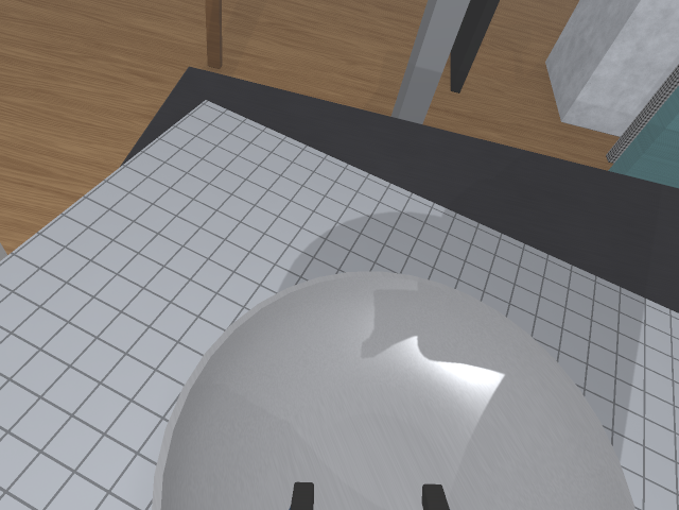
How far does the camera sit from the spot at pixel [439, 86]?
around 229.6 cm
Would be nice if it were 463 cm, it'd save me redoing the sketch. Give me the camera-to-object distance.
around 229.6 cm
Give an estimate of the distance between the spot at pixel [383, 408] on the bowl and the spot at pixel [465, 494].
around 5.5 cm
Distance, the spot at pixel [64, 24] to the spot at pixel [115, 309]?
around 231.6 cm
